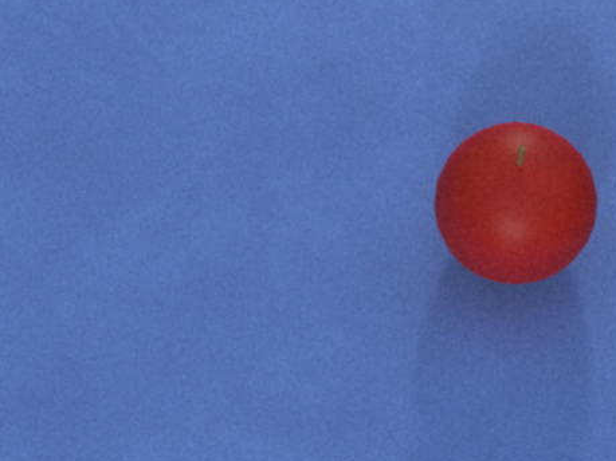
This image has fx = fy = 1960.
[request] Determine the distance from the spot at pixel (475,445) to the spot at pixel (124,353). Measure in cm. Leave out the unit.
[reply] 14
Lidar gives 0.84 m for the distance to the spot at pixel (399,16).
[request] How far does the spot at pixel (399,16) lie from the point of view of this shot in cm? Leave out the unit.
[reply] 84
